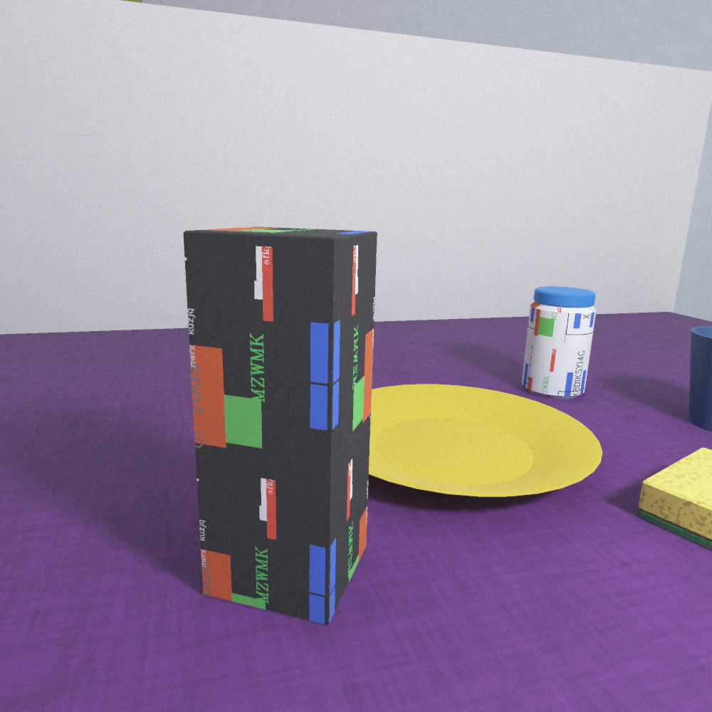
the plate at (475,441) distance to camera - 0.496 m
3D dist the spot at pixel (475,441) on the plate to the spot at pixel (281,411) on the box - 0.284 m
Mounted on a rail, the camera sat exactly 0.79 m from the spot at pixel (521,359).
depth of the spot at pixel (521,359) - 0.79 m
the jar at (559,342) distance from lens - 0.603 m
